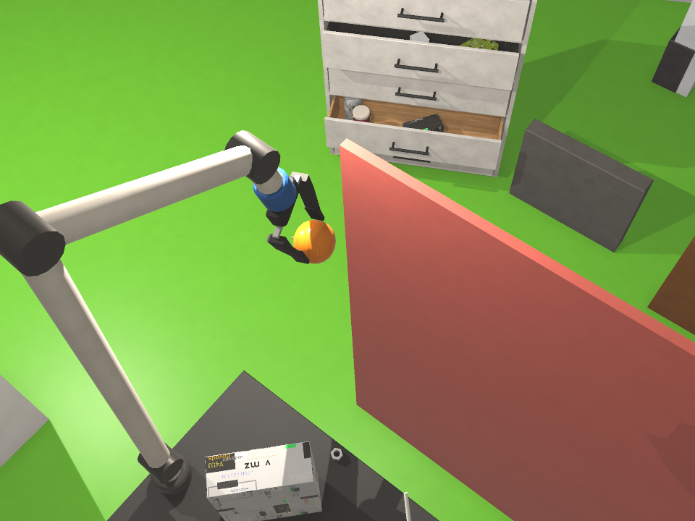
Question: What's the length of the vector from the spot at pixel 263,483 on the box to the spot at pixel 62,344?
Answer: 64.6 inches.

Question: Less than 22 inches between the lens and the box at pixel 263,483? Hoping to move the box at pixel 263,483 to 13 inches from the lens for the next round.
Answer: No.

